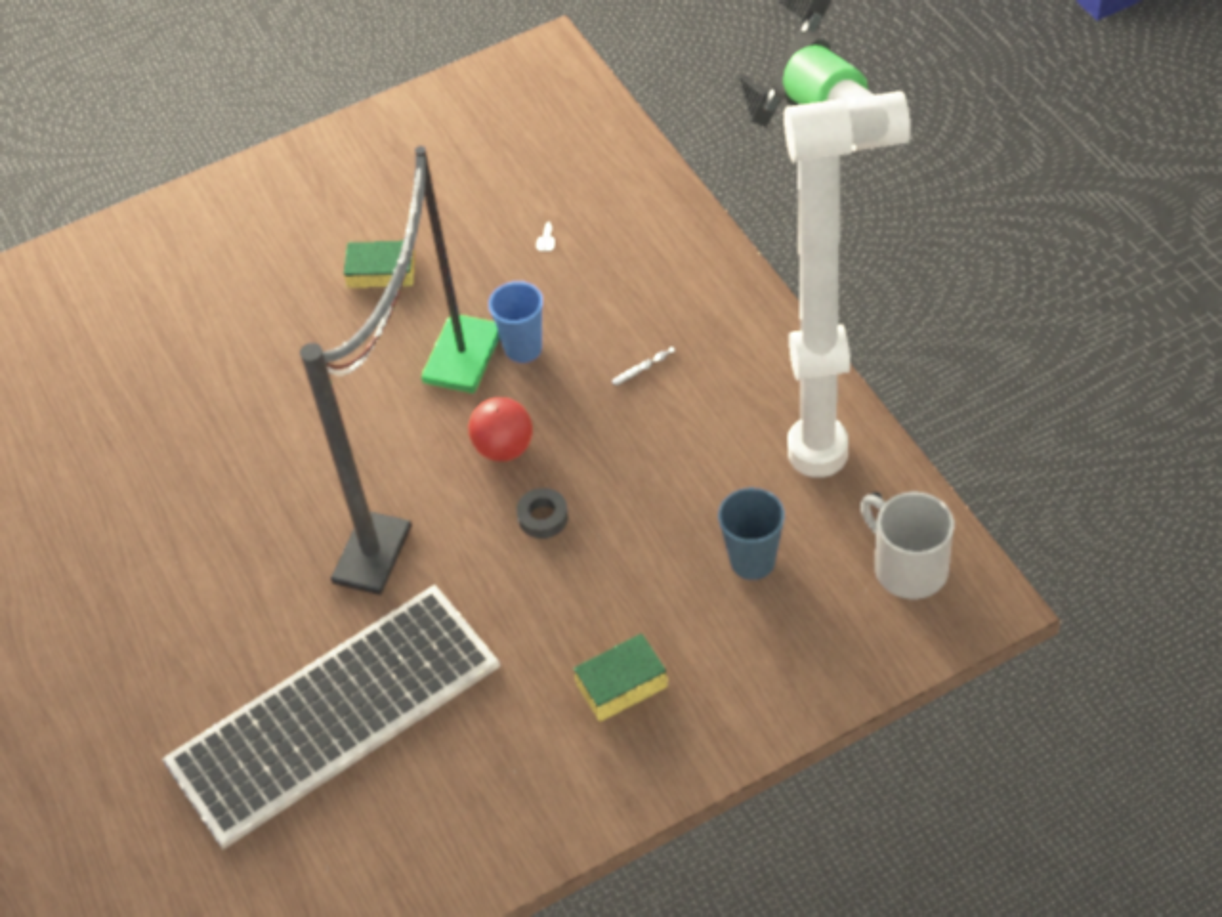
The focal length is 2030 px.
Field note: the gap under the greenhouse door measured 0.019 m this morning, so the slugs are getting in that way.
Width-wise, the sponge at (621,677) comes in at 0.09 m.
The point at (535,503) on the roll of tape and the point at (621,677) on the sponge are 0.28 m apart.
